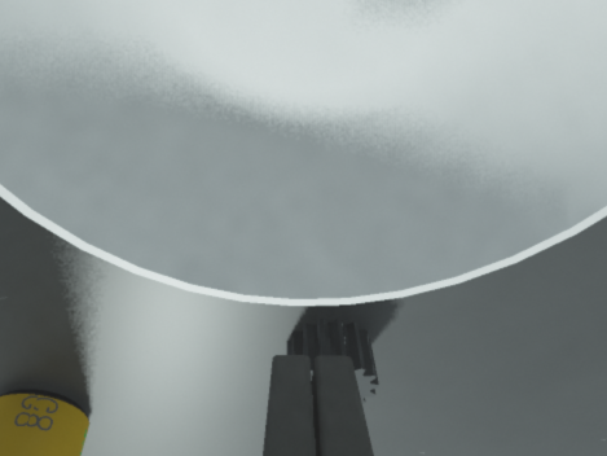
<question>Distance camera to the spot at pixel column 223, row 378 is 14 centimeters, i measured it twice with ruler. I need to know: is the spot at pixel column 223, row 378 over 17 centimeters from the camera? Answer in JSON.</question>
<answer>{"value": false}</answer>
